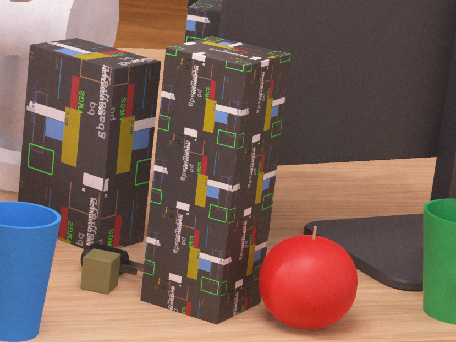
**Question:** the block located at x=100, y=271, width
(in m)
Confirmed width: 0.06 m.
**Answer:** 0.06 m

